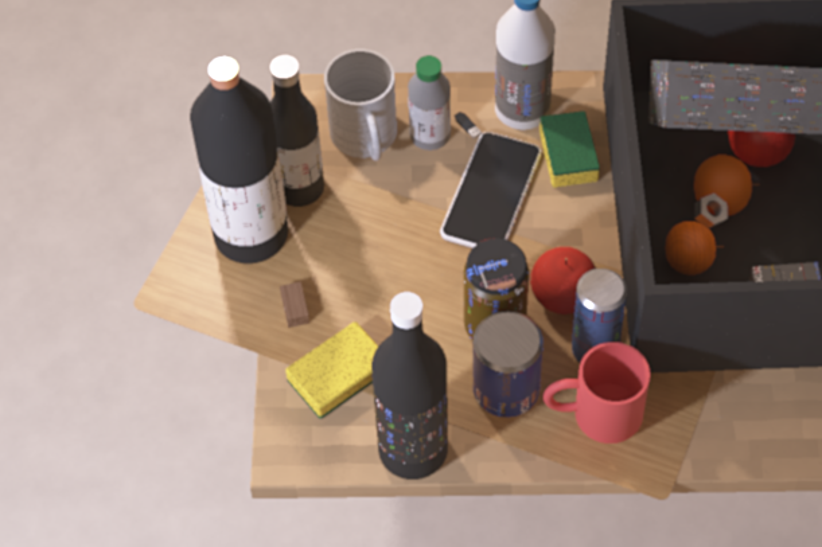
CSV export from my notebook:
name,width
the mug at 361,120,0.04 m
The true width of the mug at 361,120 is 0.04 m.
